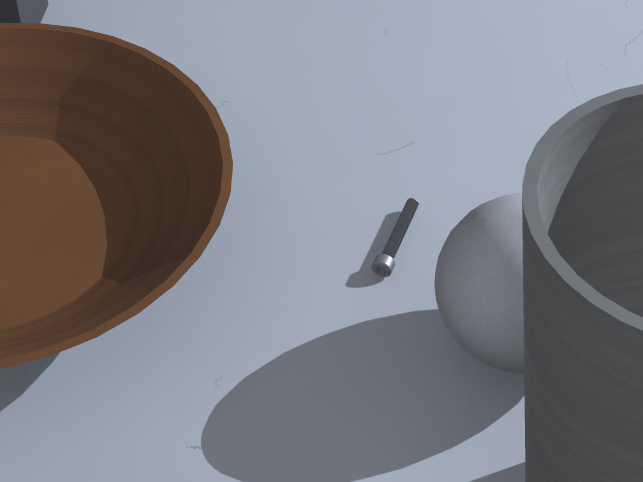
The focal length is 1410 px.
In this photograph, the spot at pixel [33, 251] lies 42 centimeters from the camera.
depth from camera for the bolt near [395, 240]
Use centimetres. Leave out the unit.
42.1

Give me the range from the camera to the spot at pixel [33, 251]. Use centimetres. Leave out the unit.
42

